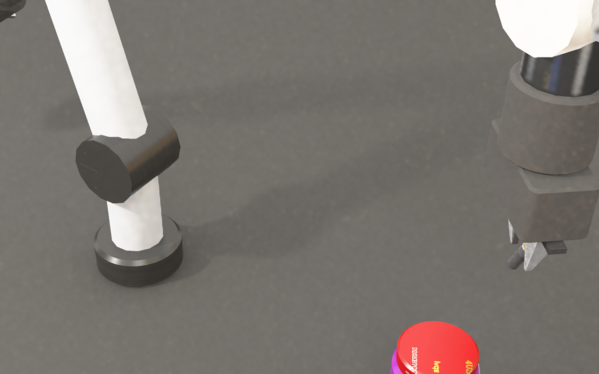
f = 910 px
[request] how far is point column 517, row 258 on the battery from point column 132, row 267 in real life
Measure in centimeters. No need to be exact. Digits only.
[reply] 38
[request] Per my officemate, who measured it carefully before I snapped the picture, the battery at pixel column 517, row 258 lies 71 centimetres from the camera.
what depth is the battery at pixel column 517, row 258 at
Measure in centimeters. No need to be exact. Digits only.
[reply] 71
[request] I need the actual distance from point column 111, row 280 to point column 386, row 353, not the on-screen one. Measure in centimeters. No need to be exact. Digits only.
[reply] 26
